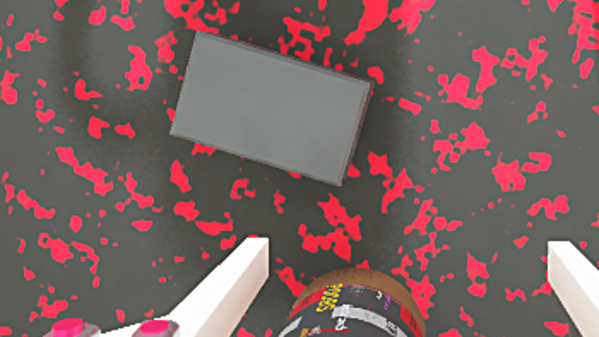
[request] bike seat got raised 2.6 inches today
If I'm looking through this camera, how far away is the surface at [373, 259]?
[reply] approximately 7.9 inches
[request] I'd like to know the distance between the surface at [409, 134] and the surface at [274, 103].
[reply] approximately 1.9 inches
